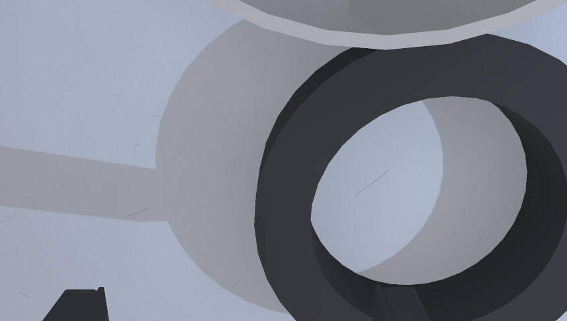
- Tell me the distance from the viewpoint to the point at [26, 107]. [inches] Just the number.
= 5.9
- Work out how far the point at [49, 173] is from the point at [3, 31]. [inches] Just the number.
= 1.9
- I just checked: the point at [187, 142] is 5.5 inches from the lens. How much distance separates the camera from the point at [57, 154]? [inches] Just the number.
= 5.6
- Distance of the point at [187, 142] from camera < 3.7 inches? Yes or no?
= no
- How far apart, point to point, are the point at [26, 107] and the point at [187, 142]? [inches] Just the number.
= 1.9
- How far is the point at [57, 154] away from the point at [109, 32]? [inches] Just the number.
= 1.6
